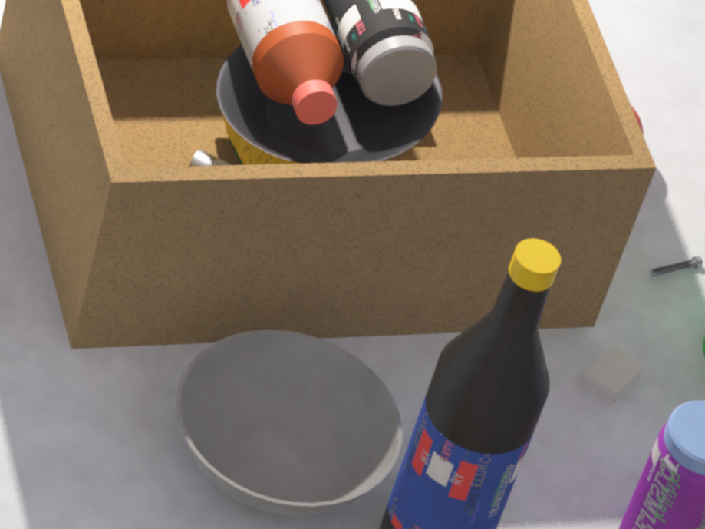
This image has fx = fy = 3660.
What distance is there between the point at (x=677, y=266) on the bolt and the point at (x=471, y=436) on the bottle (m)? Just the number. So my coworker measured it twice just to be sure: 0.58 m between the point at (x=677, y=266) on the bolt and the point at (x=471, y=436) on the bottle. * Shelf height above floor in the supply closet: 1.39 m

0.58

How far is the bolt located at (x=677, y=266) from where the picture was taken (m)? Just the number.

3.74

